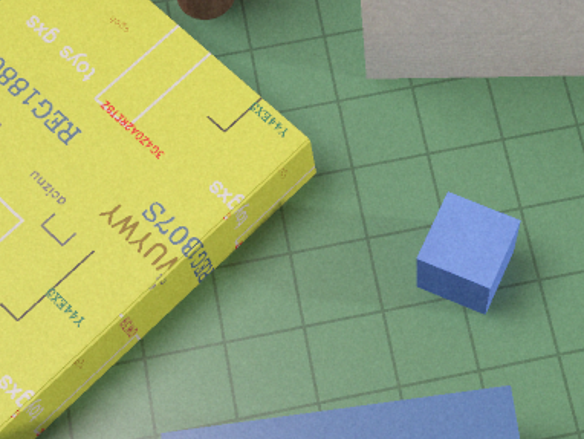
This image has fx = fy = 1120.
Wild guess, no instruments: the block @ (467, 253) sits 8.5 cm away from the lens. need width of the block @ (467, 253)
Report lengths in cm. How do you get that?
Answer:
Distance ≈ 41.5 cm
Opposite edges: (427, 236), (505, 268)
Span in the image = √((505 - 427)² + (268 - 236)²) = 84 px
Real span = distance × span in the image / focal length = 41.5 × 84 / 1120 = 3.1 cm
